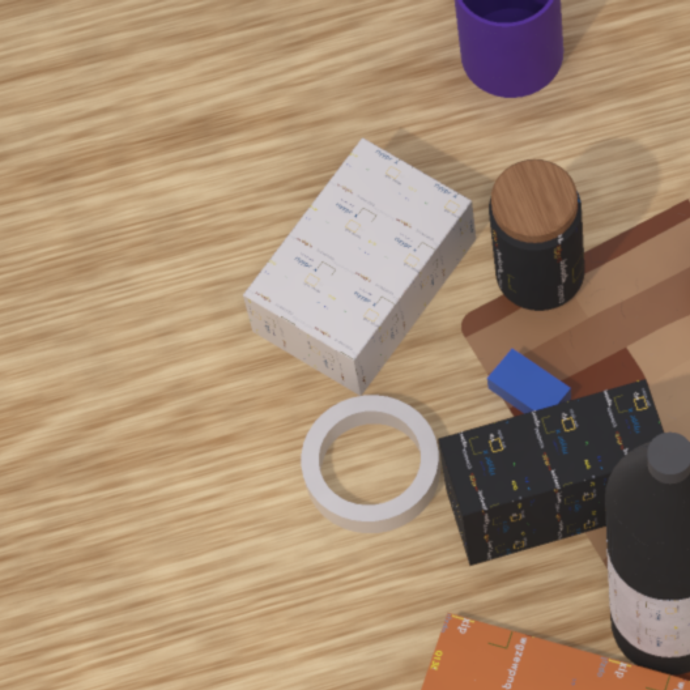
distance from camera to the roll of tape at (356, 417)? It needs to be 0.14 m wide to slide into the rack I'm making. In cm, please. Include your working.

Actual size ≈ 10.2 cm
Opposite edges: (302, 463), (439, 463)
Apparent size = 439 − 302 = 137 px
Focal length ≈ 3420 px
Distance = focal length × actual size / apparent size = 3420 × 10.2 / 137 = 254.6 cm
